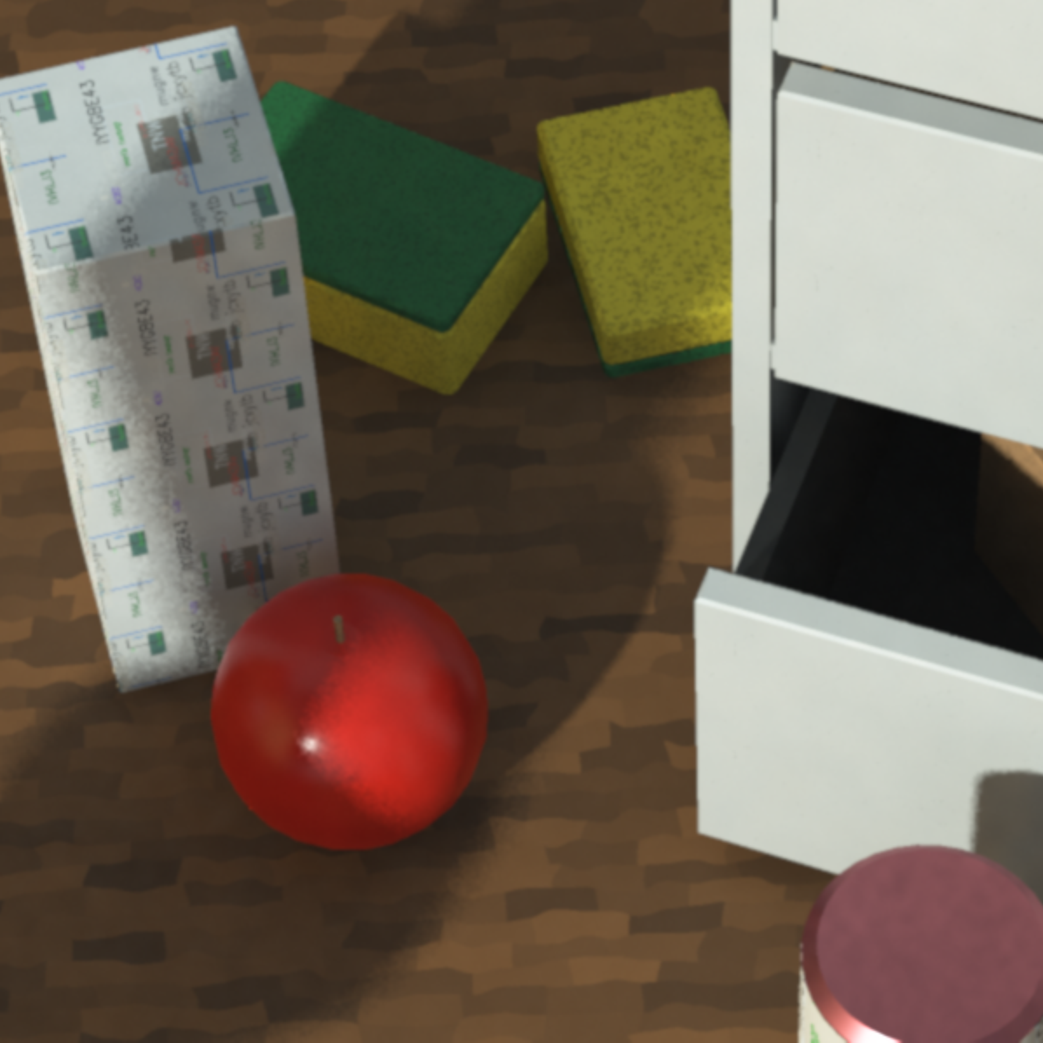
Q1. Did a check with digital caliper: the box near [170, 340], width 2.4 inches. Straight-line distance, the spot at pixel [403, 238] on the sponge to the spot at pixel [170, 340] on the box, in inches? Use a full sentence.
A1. The Euclidean distance from the spot at pixel [403, 238] on the sponge to the spot at pixel [170, 340] on the box measures 6.3 inches.

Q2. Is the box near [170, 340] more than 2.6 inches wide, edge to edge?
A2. no

